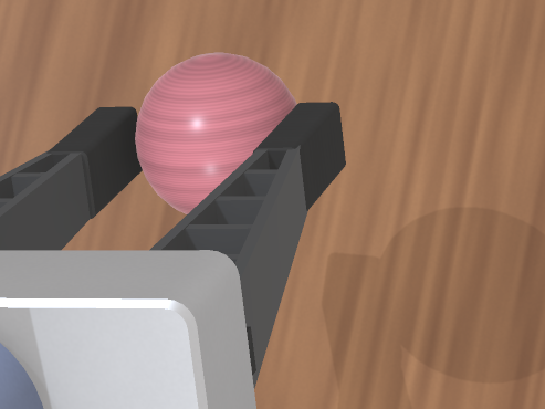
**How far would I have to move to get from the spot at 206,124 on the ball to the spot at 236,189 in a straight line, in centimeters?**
Around 4.2 centimetres, point to point.

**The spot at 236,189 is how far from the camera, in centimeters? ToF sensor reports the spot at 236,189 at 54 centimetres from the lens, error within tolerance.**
The stated value is 54 centimetres.

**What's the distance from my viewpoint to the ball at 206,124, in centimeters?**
57.8 centimetres from the camera.

